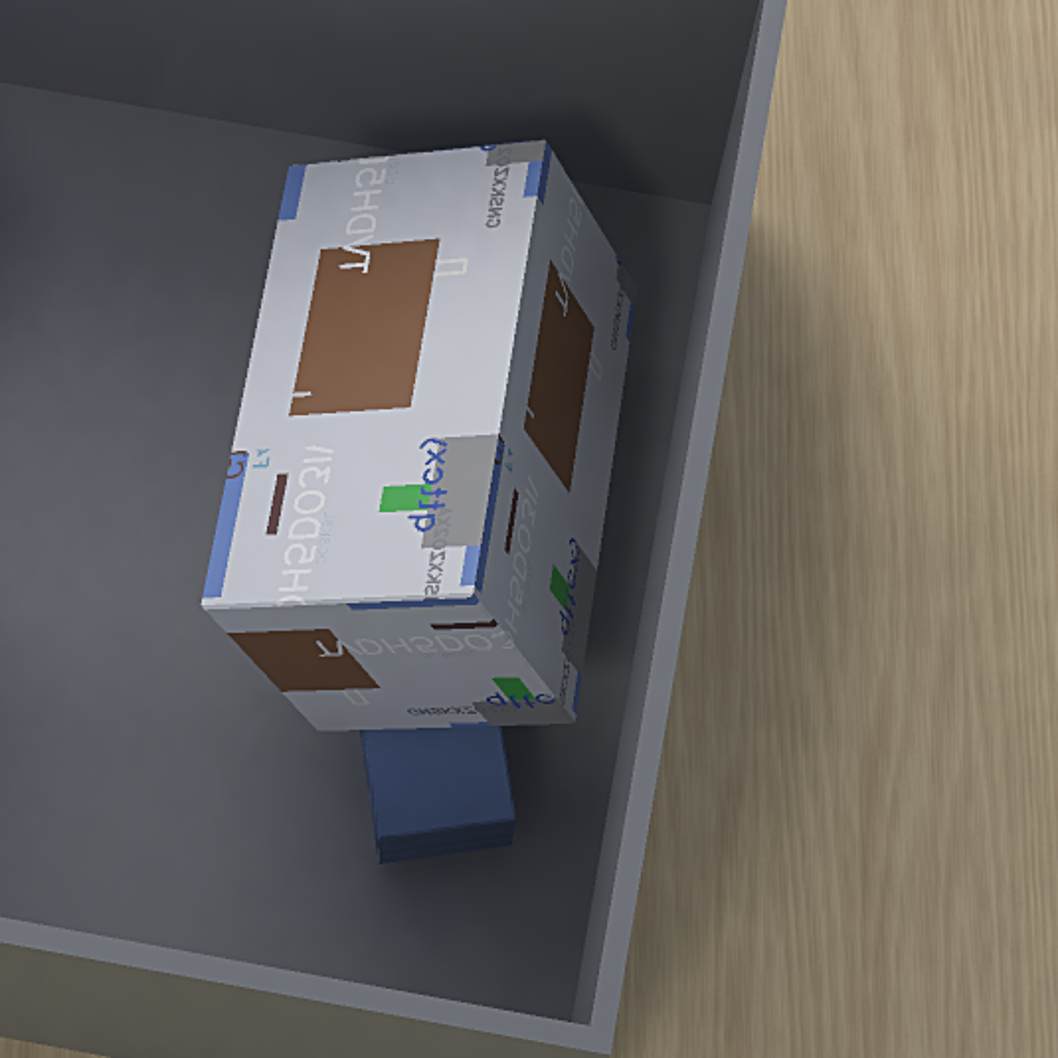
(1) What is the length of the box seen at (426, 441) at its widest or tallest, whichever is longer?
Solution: 0.143 m end to end.
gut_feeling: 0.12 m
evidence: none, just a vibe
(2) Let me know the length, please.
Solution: My estimate is 0.143 m.
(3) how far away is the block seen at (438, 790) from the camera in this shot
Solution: Maybe 0.862 m.
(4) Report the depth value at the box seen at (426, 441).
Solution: Approximately 0.813 m.
